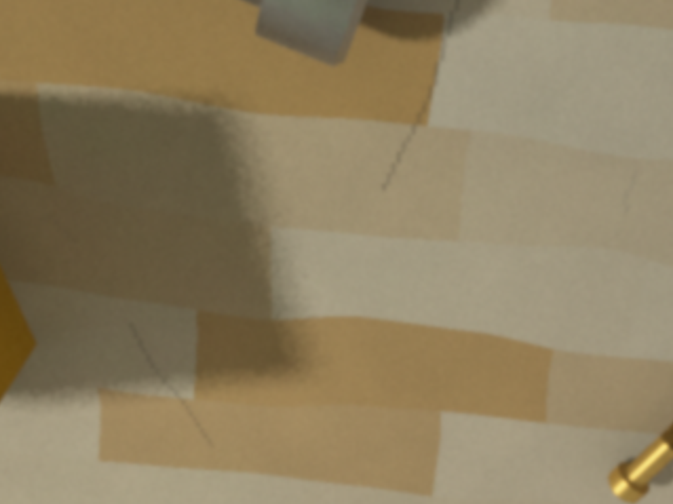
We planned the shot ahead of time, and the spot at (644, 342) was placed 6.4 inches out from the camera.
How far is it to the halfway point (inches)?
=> 3.2 inches
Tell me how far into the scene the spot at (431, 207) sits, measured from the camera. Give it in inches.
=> Around 6.1 inches
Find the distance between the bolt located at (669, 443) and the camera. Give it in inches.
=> Around 6.5 inches
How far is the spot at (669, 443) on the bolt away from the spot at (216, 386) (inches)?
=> Around 3 inches
